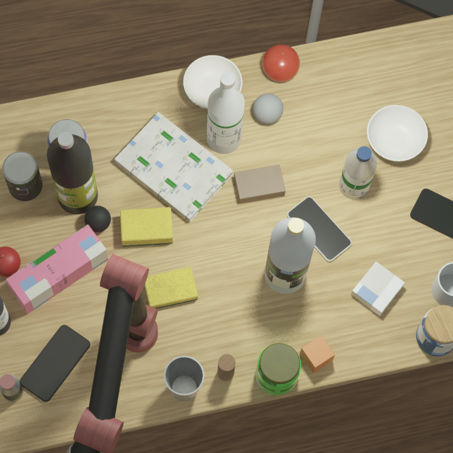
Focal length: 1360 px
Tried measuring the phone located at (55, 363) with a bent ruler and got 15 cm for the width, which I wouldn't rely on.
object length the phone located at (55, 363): 16 cm
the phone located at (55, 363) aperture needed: 7 cm
